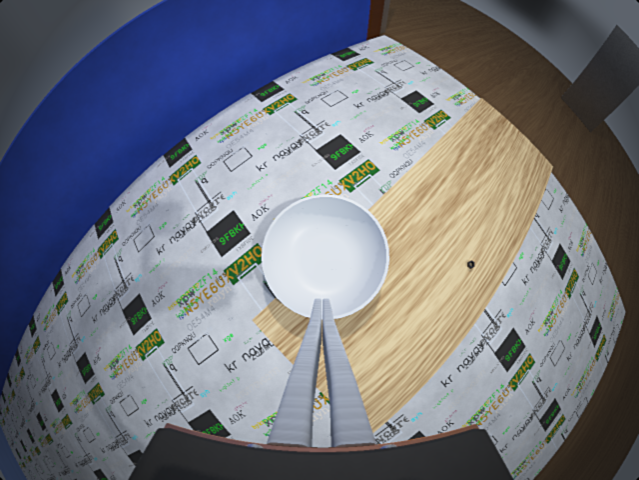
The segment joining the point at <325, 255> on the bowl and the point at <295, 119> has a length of 22.1 centimeters.
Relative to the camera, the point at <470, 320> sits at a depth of 26.4 centimeters.
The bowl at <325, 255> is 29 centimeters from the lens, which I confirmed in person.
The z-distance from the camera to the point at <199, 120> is 41.6 centimeters.
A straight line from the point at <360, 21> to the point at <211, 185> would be 52.9 centimeters long.
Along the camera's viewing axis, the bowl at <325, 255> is 29 centimeters out.
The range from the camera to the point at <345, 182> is 32 centimeters.
